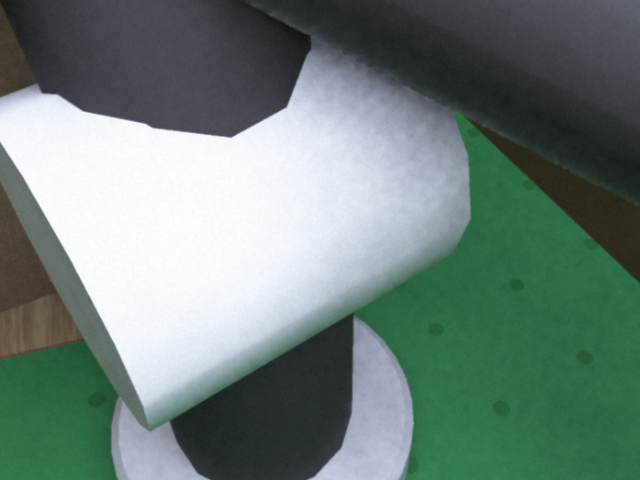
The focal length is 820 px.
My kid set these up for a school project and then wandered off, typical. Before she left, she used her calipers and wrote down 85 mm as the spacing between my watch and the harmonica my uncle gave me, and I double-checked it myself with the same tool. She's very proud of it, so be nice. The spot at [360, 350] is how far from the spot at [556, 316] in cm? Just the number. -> 12
